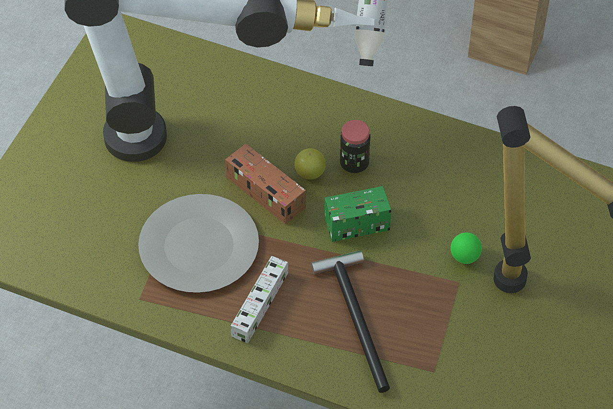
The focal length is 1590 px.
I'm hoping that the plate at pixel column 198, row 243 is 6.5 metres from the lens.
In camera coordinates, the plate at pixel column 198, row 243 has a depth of 3.42 metres.
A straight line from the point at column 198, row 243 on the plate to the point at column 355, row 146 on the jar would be 0.4 metres long.
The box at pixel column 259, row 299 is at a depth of 3.29 metres.
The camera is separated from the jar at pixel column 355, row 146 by 3.46 metres.
